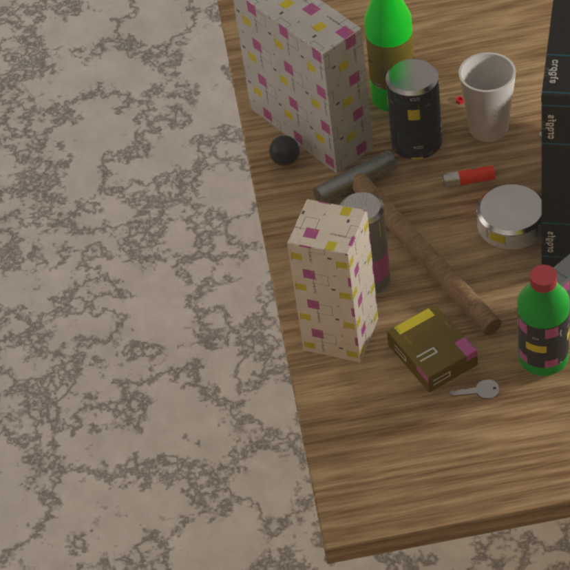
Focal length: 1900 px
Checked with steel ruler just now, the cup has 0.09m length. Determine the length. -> It's 0.09m long.
